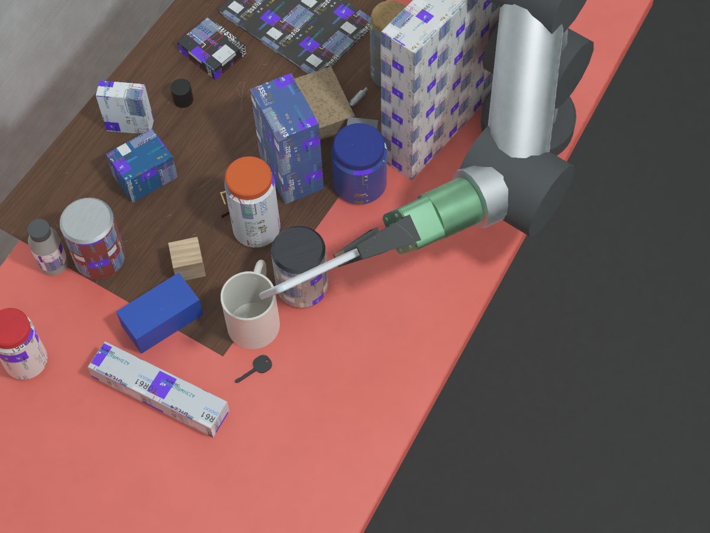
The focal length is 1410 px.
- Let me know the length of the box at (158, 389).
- 0.2 m
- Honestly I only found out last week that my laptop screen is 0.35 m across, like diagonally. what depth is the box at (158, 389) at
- 1.89 m
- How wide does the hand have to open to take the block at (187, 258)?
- 0.04 m
